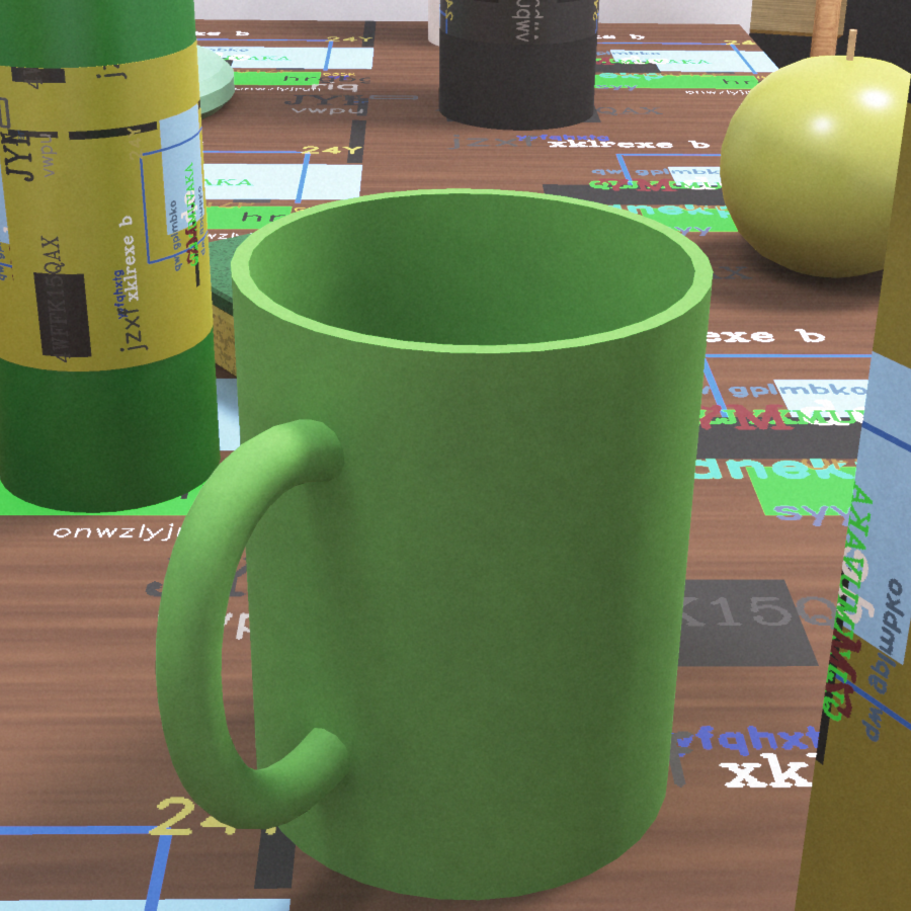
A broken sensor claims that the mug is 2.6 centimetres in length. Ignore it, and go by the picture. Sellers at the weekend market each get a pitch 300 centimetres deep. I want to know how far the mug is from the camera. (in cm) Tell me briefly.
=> The camera sees the mug at a depth of 25.7 centimetres.
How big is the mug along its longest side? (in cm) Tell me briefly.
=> The longest visible dimension of the mug is 13.3 centimetres.
